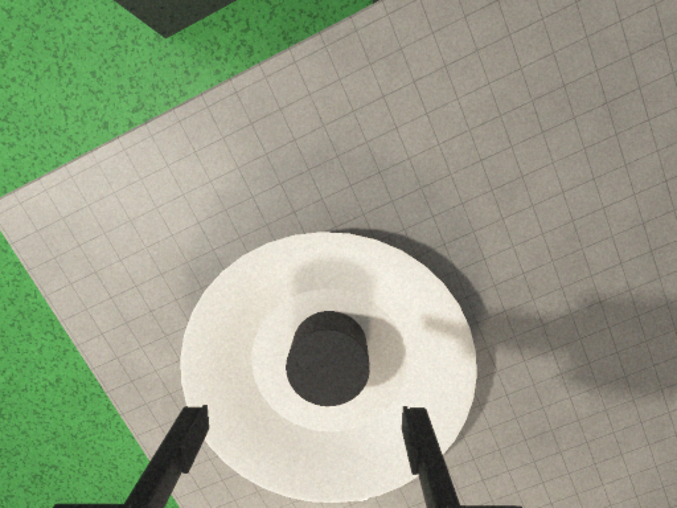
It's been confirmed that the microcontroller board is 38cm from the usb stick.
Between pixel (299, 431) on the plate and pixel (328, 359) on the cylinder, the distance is 8cm.
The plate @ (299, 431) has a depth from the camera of 26cm.
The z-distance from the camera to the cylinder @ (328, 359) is 22cm.
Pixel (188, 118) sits 23cm from the camera.
